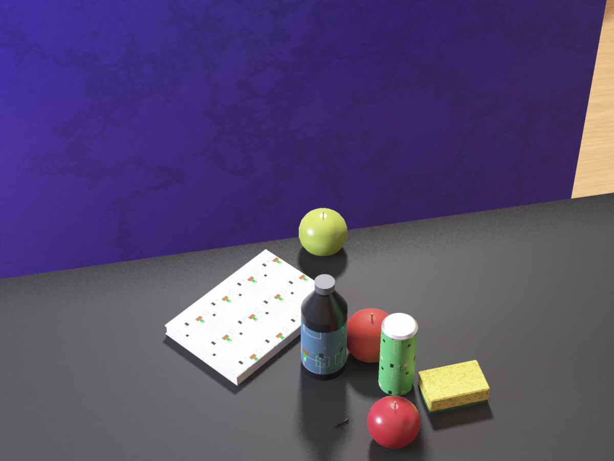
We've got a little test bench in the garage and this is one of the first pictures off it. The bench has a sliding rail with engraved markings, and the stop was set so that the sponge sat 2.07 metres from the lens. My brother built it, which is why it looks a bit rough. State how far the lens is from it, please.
2.07 metres

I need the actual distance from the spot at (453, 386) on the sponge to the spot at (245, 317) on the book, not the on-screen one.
0.35 metres

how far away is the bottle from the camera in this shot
2.04 metres

